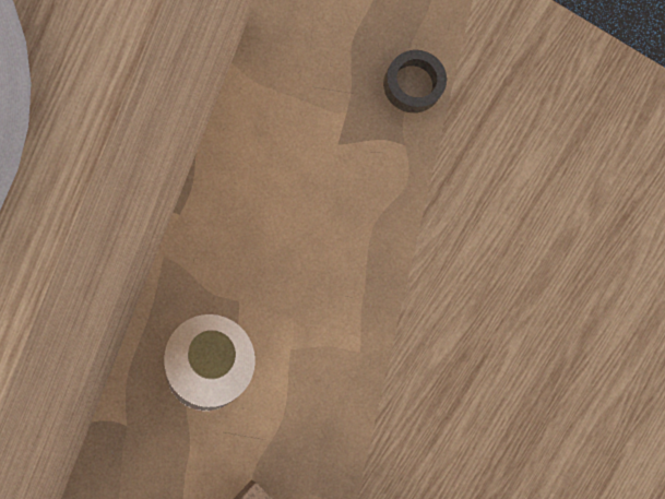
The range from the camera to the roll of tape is 38.8in.
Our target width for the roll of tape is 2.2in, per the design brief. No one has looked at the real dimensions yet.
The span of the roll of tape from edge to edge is 2.1in.
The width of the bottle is 2.3in.
